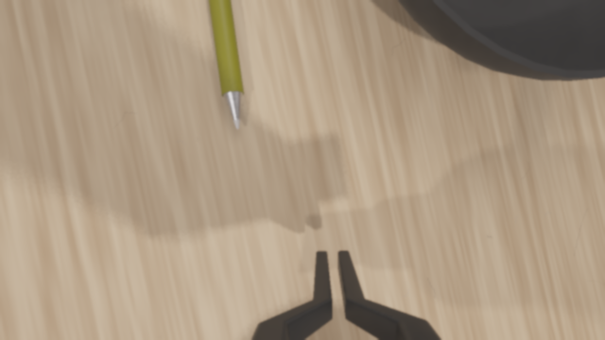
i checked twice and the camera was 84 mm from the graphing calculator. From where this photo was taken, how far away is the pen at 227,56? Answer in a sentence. The pen at 227,56 sits about 153 mm away.
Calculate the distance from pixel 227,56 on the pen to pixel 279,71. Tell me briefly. About 27 mm, straight-line.
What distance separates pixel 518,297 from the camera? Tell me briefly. 190 mm.
